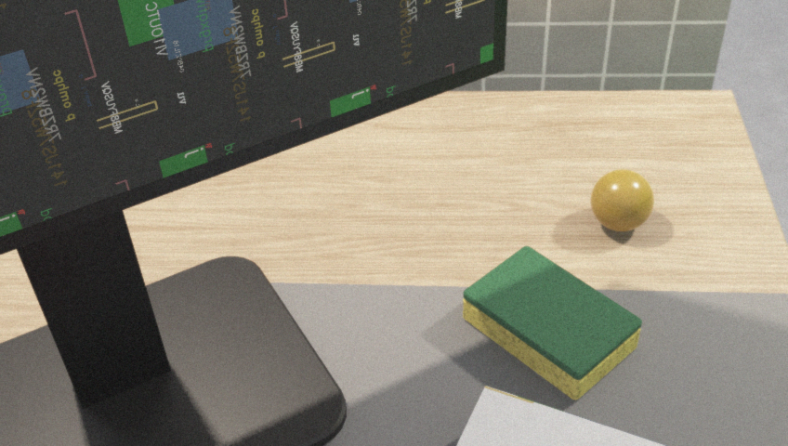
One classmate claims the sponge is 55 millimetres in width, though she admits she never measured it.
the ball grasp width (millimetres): 41
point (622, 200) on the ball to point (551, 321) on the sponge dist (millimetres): 114
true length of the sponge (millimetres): 97
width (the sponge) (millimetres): 65
